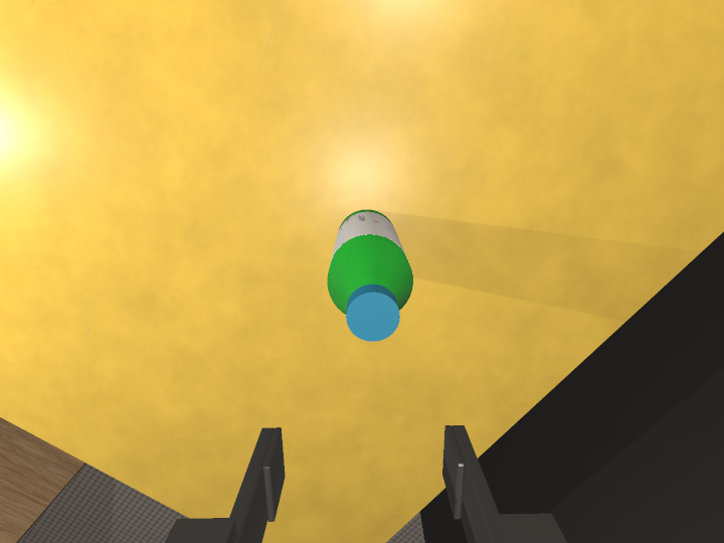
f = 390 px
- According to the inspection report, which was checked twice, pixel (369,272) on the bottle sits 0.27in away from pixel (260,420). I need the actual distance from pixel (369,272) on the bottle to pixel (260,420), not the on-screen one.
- It looks closer to 12.3in, so I'd double-check that 0.27in.
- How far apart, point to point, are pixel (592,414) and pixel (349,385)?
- 18.2in.
